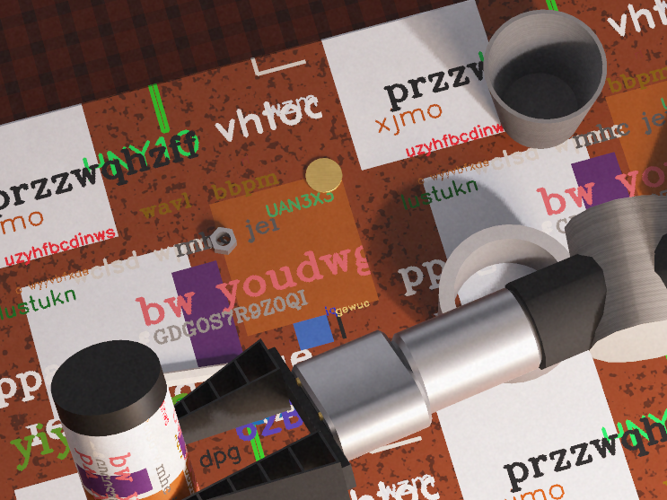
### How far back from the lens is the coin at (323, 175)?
2.16 metres

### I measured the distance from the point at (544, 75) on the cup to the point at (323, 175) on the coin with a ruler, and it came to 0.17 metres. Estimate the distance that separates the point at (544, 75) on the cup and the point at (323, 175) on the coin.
0.17 metres

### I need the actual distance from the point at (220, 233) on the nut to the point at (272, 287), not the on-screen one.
0.05 metres

